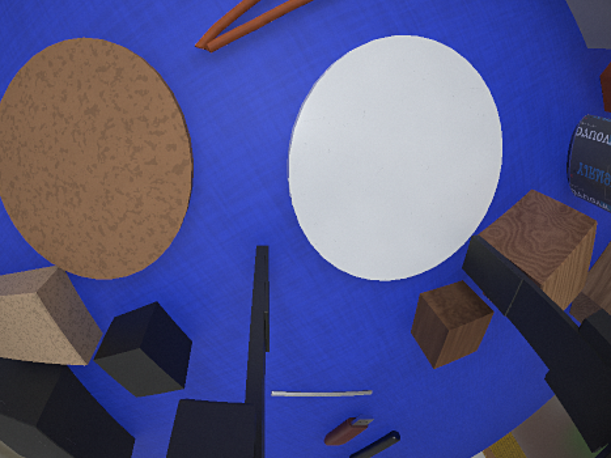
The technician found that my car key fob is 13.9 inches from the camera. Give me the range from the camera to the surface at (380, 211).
About 4 inches.
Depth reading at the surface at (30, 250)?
About 3.3 inches.
